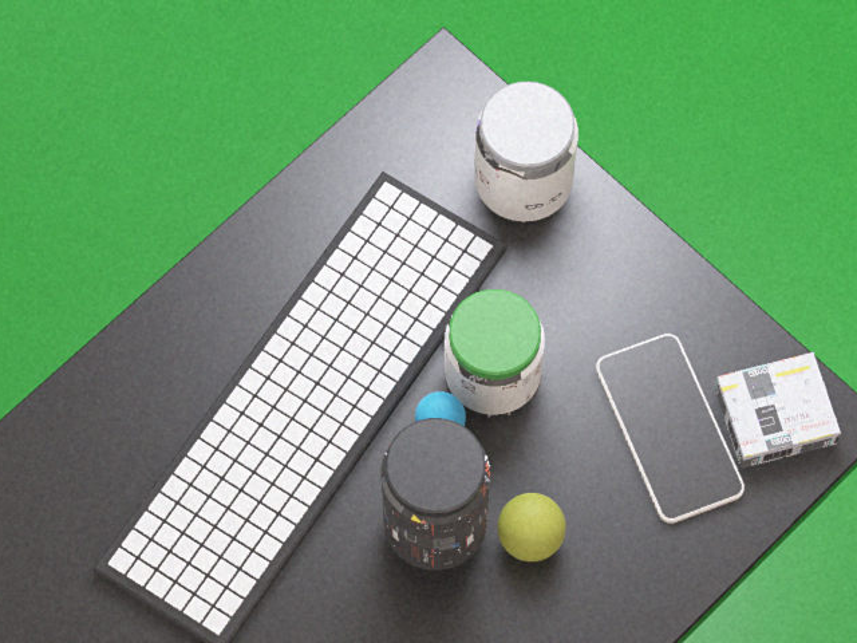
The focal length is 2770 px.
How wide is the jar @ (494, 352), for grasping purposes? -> I'd estimate 0.08 m.
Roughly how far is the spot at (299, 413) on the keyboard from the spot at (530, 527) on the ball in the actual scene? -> I get 0.23 m.
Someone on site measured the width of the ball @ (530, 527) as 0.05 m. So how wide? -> 0.05 m wide.
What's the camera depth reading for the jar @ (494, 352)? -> 2.11 m from the camera.
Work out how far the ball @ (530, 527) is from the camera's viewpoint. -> It's 2.11 m away.
